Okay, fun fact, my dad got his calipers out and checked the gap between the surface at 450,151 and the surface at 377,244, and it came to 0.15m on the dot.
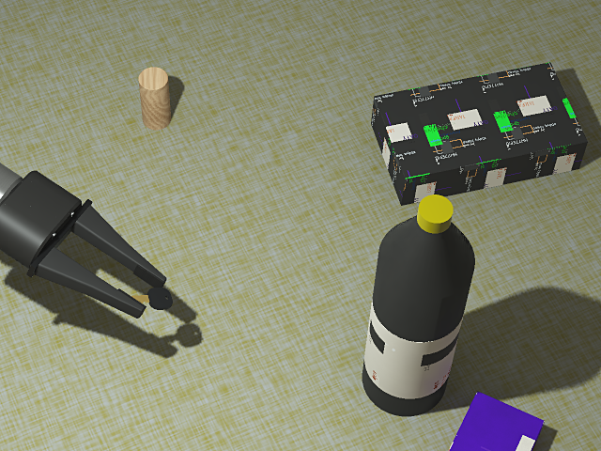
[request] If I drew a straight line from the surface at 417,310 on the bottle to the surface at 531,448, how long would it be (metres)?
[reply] 0.26m
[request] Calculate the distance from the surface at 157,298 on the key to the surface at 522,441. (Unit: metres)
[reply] 0.44m
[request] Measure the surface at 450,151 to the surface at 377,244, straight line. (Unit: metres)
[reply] 0.15m
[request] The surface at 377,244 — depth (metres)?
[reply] 1.84m
